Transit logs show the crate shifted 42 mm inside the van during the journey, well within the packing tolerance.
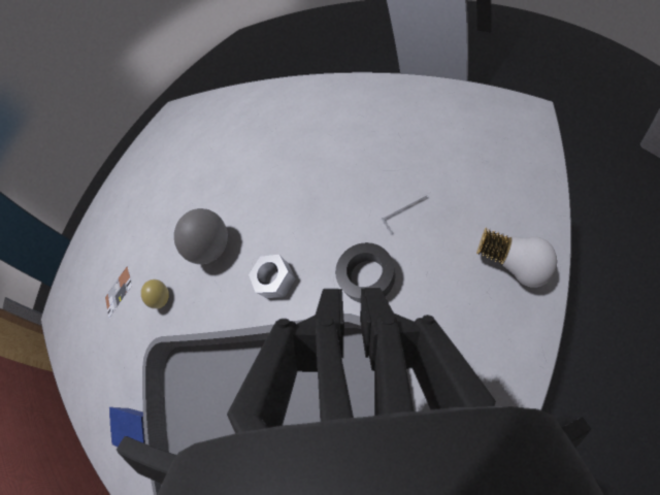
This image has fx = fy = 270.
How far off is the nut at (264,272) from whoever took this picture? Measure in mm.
270 mm

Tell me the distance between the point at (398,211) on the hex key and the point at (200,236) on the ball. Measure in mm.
209 mm

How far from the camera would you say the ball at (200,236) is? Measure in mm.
260 mm

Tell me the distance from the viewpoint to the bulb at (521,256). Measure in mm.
174 mm

